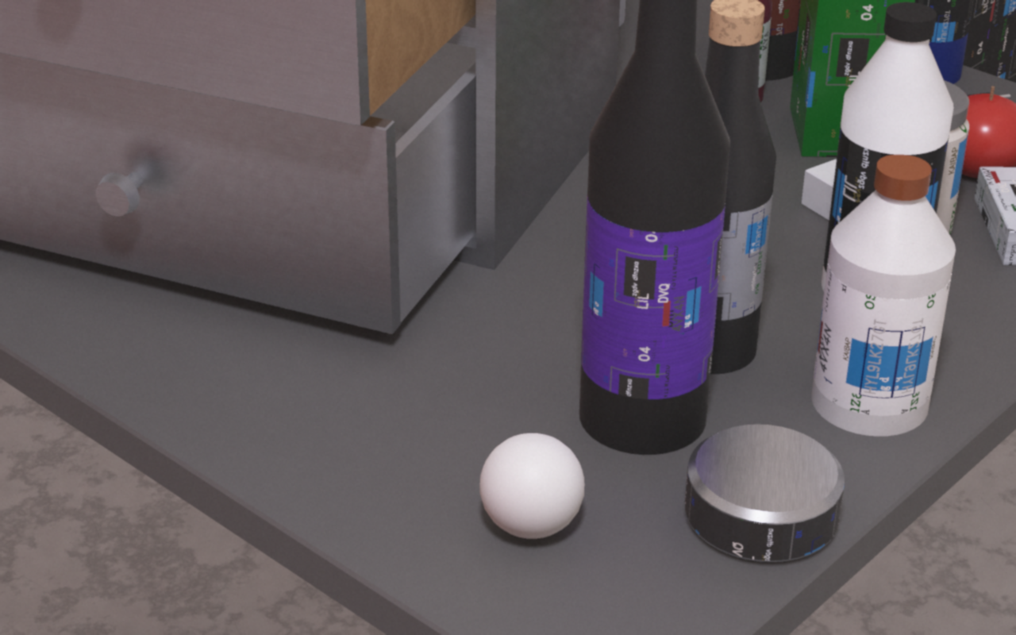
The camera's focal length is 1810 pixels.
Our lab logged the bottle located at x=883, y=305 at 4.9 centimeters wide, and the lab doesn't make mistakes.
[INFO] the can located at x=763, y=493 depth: 69 centimeters
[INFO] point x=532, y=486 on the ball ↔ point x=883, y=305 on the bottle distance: 16.4 centimeters
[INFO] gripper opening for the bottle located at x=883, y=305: 4.9 centimeters
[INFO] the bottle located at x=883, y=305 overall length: 12.1 centimeters
